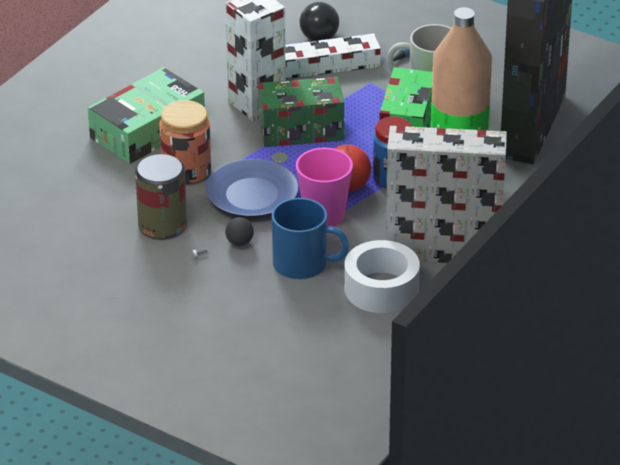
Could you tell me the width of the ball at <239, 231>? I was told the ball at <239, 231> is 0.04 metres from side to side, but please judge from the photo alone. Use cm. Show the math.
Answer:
Distance ≈ 384.6 cm
Edges: (225, 231), (253, 231)
Apparent span = 253 - 225 = 28 px
Focal length ≈ 2580 px
Physical span = distance · apparent span / focal length = 384.6 · 28 / 2580 = 4.2 cm
